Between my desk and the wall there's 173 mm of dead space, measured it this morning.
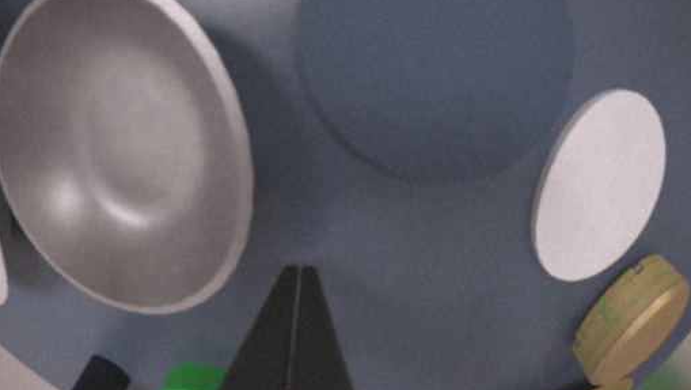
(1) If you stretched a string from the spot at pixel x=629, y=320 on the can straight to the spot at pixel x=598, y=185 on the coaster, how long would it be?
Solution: 79 mm
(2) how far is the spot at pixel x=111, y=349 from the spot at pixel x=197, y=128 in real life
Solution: 170 mm
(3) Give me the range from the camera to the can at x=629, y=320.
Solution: 100 mm
